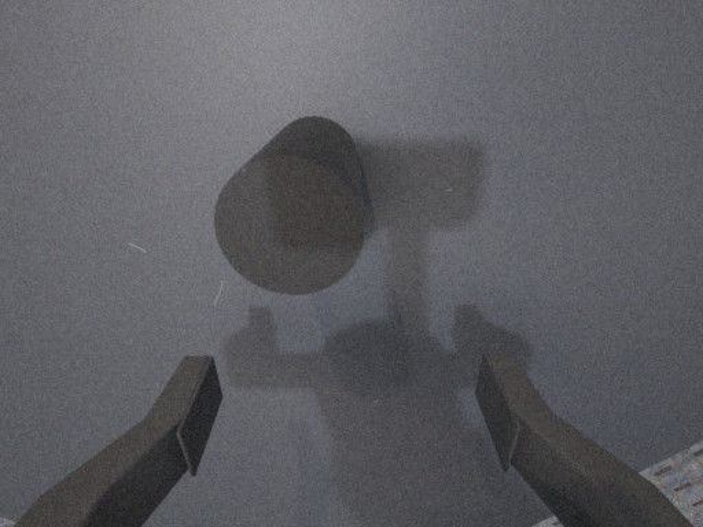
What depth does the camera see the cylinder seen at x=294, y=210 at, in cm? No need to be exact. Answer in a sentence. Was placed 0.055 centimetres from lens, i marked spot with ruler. About 9 centimetres, going by the photo. Is 0.055 centimetres a typo?
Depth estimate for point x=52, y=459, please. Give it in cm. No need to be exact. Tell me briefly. It's 25 centimetres away.
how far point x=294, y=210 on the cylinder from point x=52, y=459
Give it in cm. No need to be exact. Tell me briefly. ~28 centimetres
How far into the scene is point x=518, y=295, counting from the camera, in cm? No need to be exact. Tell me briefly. That's 19 centimetres.
